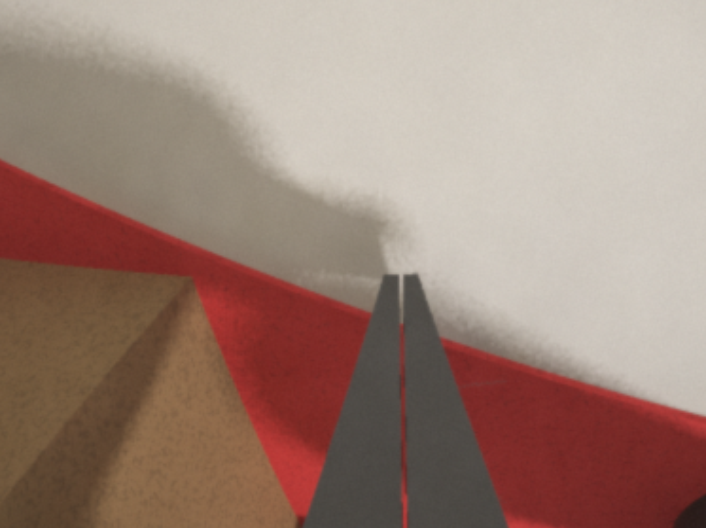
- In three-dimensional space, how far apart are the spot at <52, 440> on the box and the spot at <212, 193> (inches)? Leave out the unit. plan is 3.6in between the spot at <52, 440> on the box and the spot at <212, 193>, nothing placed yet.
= 2.4
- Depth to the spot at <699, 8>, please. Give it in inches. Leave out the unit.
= 2.9
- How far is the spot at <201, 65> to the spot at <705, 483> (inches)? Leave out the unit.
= 6.1
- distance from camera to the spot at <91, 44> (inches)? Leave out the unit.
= 4.5
